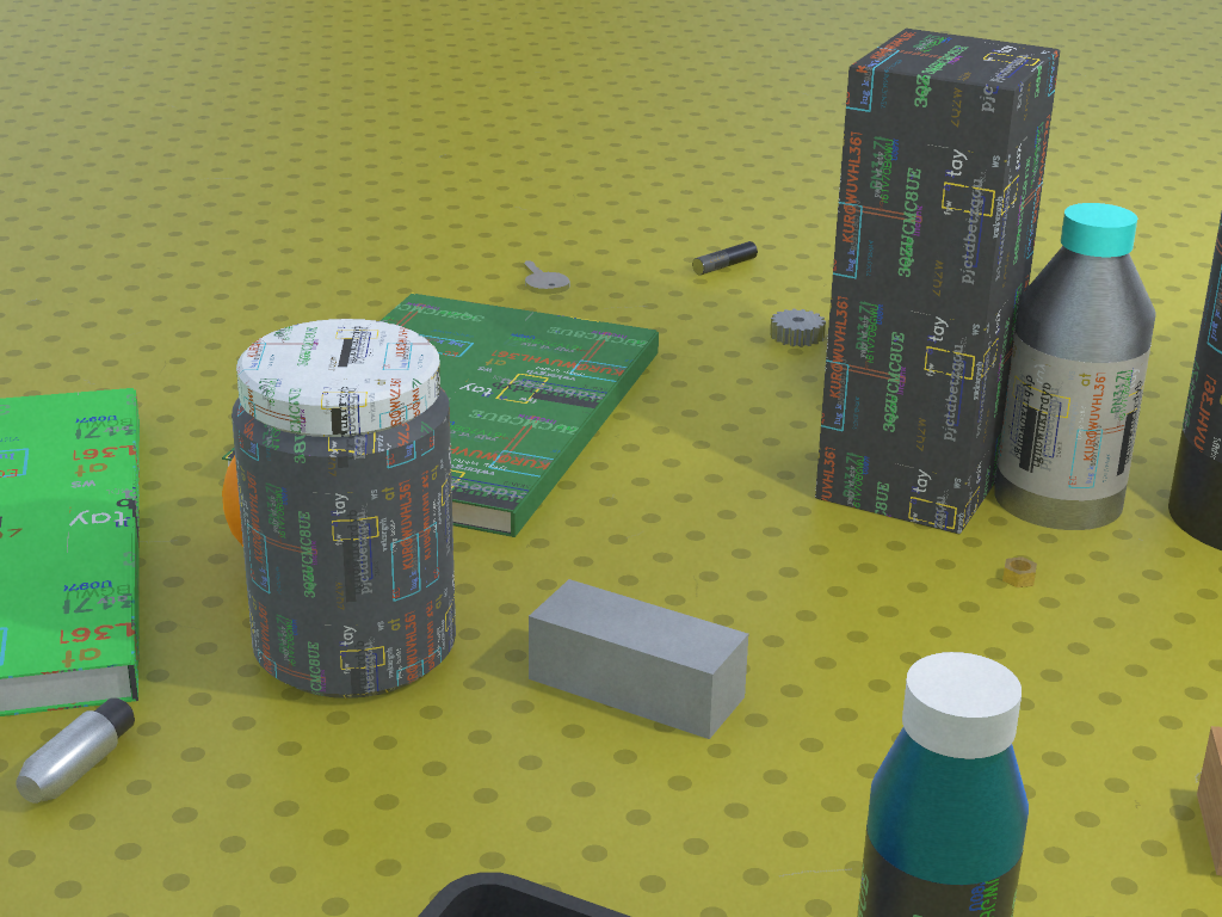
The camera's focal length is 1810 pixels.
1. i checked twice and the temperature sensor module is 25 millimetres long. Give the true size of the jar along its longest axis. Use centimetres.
roughly 14 centimeters
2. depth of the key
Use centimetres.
roughly 103.6 centimeters
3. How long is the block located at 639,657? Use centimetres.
roughly 8.4 centimeters
